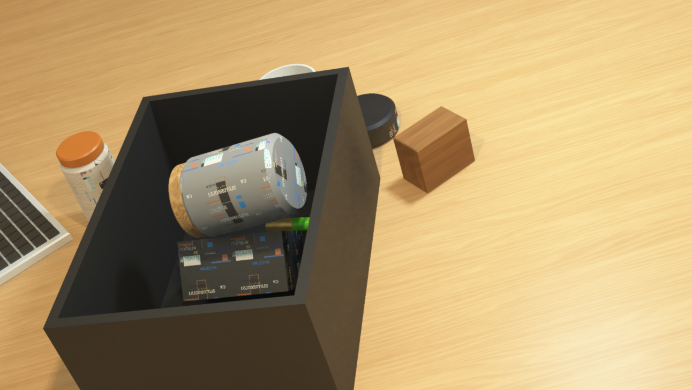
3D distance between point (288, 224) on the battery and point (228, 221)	0.07 m
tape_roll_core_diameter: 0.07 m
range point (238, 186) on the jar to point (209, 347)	0.17 m
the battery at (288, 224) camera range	1.13 m
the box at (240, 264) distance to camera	1.15 m
